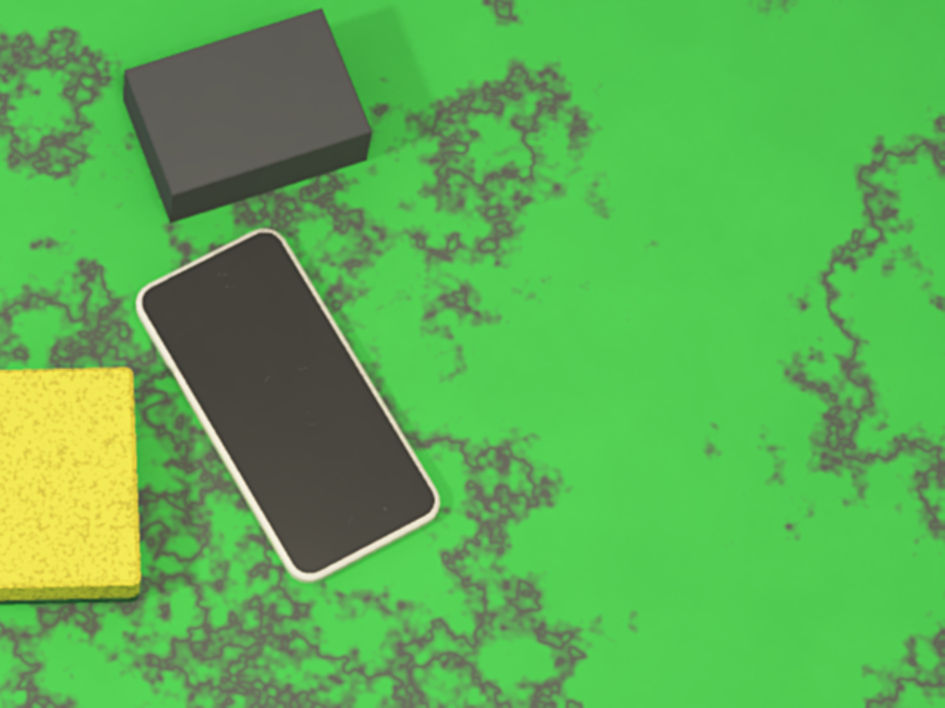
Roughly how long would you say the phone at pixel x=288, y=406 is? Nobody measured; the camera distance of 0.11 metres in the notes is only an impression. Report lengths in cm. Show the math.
Depth ~ 191.1 cm
Edge pixels: (202, 258), (374, 552)
Size in the image = sqrt((374 - 202)**2 + (552 - 258)**2) = 341 px
Focal length ~ 4350 px
Actual size = depth * size in the image / focal length = 191.1 * 341 / 4350 = 15.0 cm
